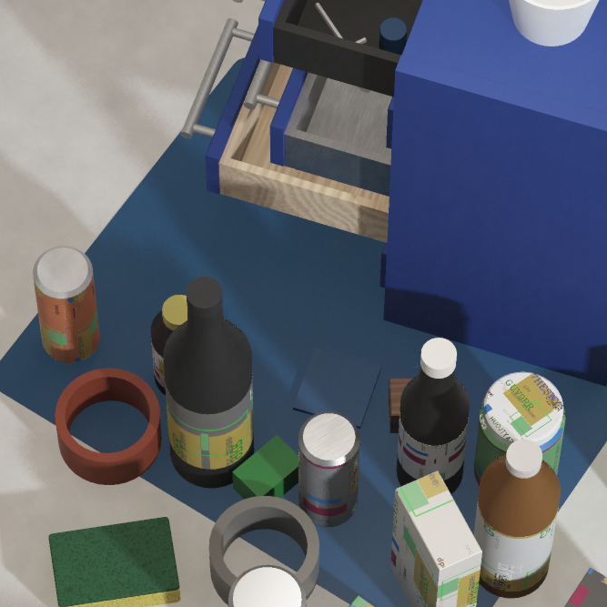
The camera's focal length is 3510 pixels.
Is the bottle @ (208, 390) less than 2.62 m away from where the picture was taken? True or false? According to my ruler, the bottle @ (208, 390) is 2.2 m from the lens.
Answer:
true
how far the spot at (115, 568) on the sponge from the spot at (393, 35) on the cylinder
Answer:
It comes to 0.4 m.
